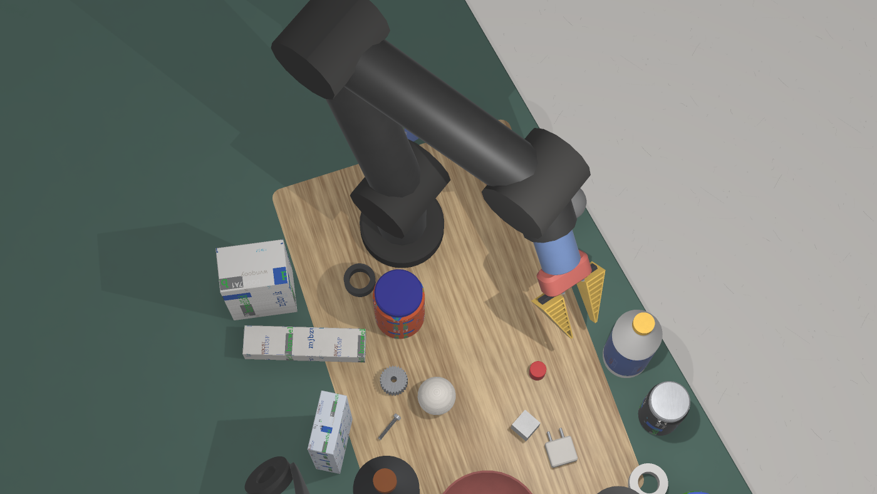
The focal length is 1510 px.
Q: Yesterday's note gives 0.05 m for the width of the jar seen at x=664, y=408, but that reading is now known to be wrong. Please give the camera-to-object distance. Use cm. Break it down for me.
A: Physical size ≈ 6.2 cm
Edge pixels: (646, 395), (681, 421)
Apparent size = √((681 - 646)² + (421 - 395)²) = 44 px
Depth = focal length × physical size / apparent size = 1510 × 6.2 / 44 = 212.8 cm
